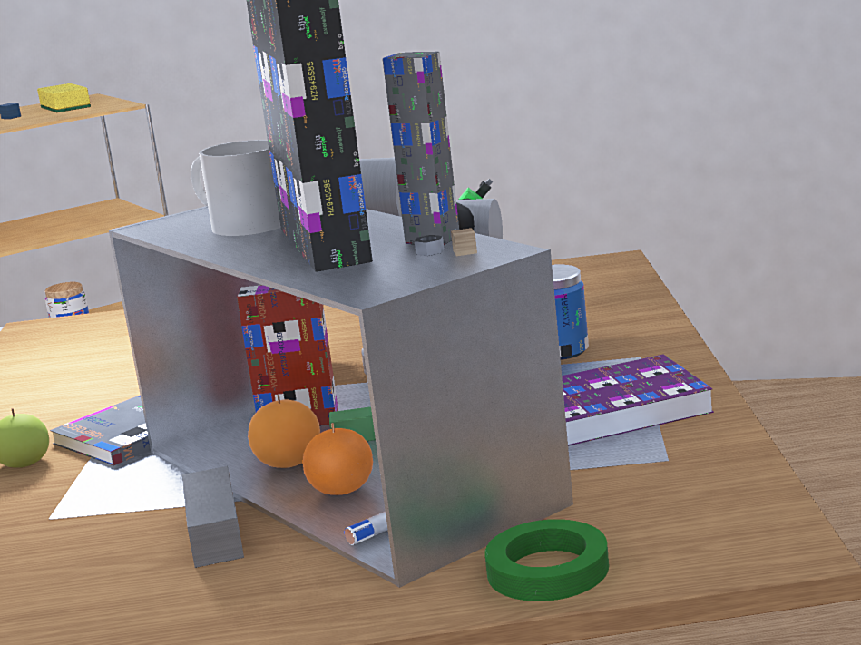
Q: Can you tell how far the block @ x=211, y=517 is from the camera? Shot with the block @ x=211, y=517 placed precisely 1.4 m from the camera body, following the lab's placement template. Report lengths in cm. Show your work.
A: Distance = 140.0 cm (from the question)
No estimate is needed, so the answer is 140.0 cm.
